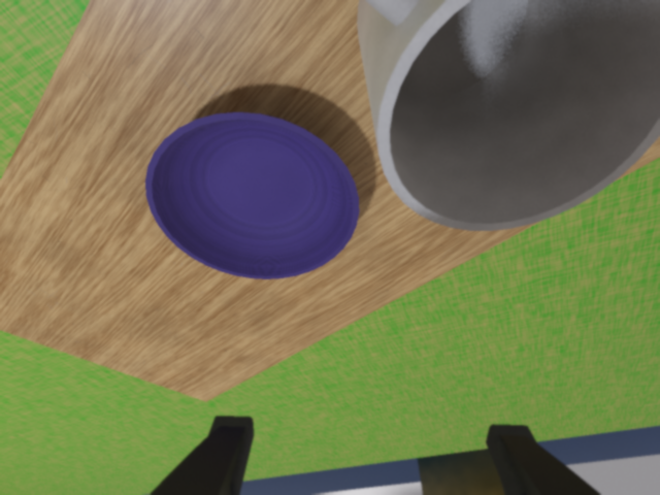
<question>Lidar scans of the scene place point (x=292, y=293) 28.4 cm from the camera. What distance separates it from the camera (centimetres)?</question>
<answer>28.4 cm</answer>
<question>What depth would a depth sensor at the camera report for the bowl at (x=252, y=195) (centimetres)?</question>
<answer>21.5 cm</answer>
